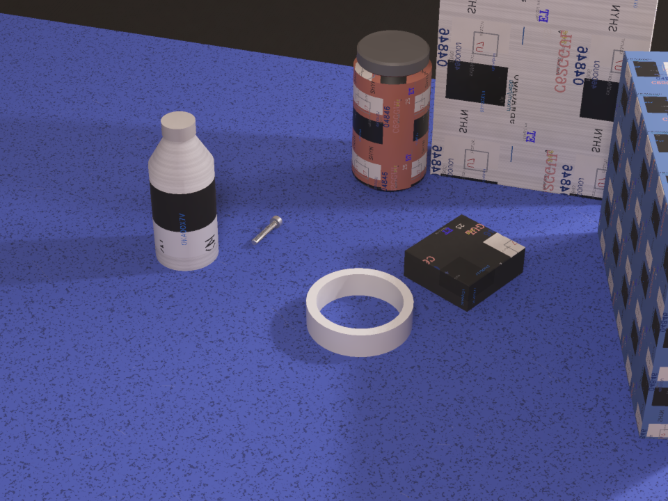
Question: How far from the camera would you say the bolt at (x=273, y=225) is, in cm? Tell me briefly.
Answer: The z-distance from the camera to the bolt at (x=273, y=225) is 132.7 cm.

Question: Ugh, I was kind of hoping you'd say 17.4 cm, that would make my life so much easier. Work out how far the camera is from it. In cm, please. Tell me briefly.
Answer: The z-distance from the camera to the bolt at (x=273, y=225) is 132.7 cm.

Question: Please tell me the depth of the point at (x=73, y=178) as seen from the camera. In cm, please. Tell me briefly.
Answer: The point at (x=73, y=178) is at a depth of 140.2 cm.

